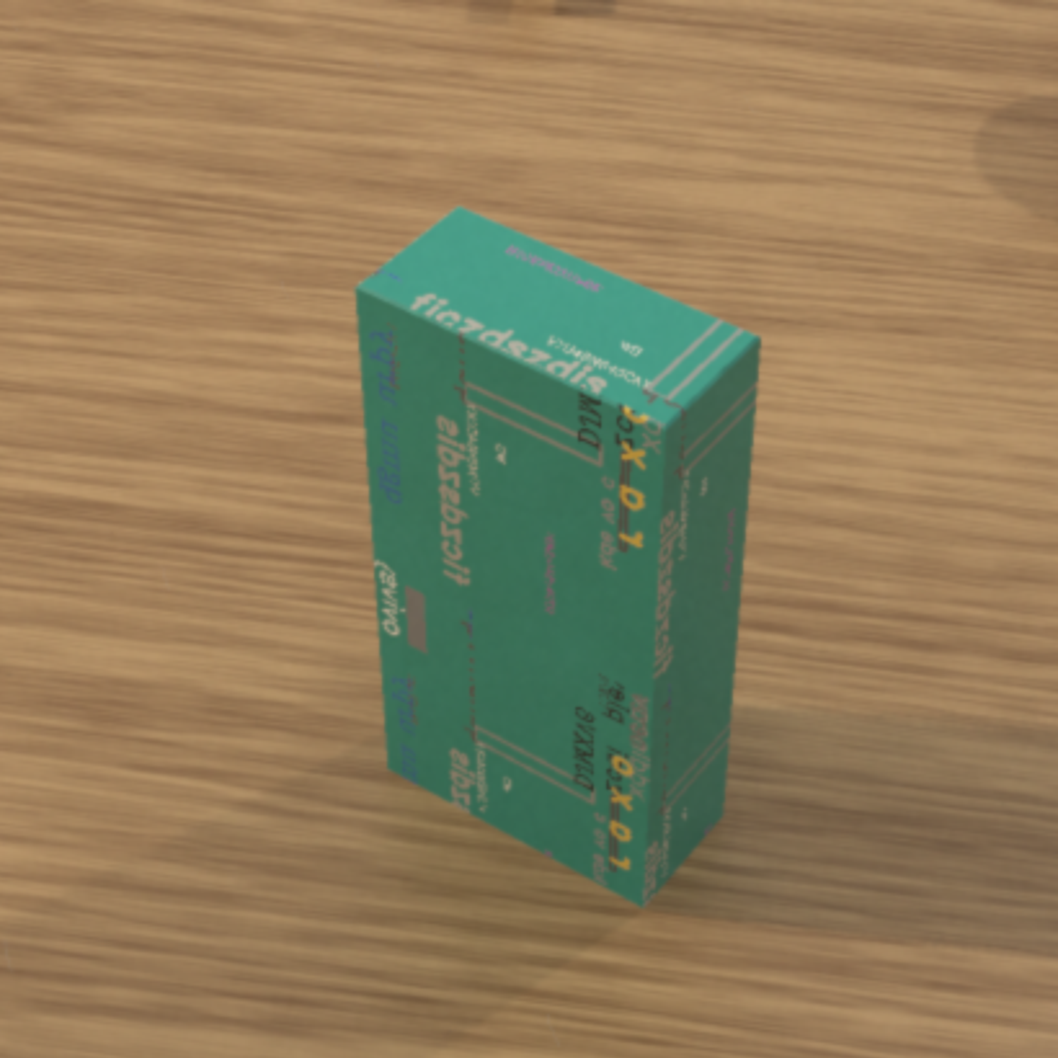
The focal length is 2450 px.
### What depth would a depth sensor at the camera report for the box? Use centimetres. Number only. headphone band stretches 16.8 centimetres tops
62.3

